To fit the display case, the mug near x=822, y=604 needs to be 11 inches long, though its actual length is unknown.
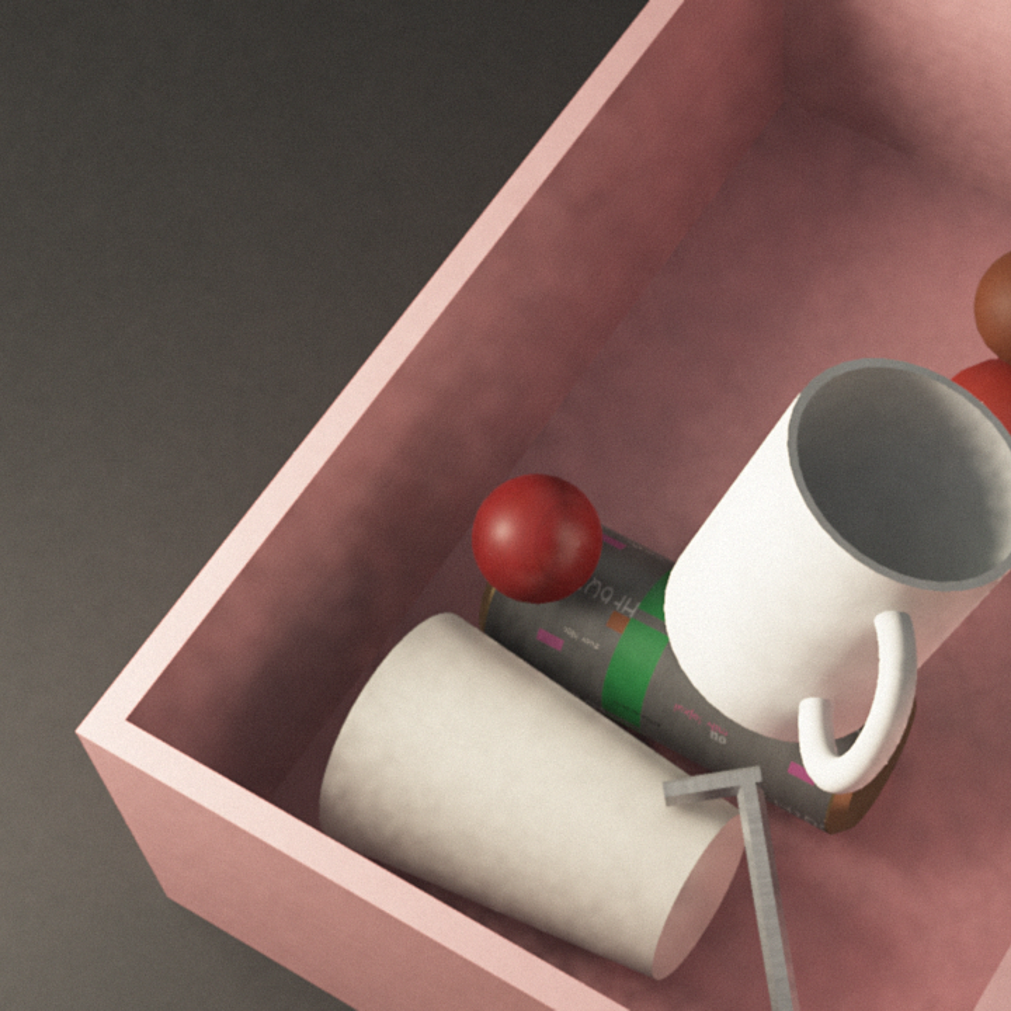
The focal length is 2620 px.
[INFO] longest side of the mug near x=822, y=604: 5 inches
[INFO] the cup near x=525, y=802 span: 5 inches
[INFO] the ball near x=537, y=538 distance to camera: 31 inches
